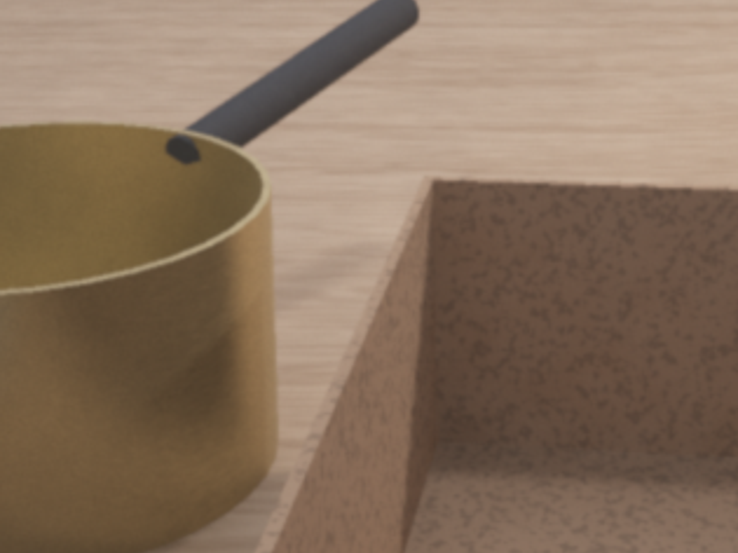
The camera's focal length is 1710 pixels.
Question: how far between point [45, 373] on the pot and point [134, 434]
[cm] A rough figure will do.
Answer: 4 cm

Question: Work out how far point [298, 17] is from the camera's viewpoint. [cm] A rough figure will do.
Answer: 142 cm

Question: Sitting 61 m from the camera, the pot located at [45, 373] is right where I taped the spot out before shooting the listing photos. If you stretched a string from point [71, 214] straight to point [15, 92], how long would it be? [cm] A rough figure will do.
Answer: 47 cm

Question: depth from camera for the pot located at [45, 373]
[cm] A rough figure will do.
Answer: Roughly 61 cm. The 61 m figure must have the wrong number or unit.

